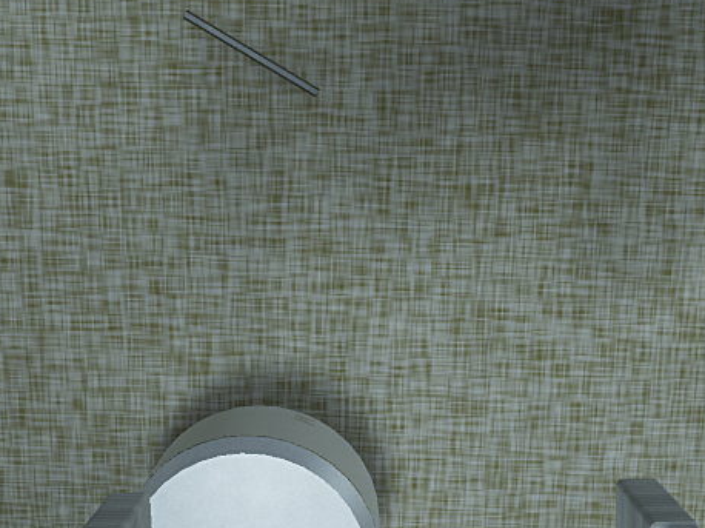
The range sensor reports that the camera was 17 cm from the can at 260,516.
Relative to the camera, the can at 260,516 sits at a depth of 17 cm.
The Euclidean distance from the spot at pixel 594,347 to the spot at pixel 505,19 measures 9 cm.
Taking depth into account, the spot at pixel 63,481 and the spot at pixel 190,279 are 6.8 cm apart.
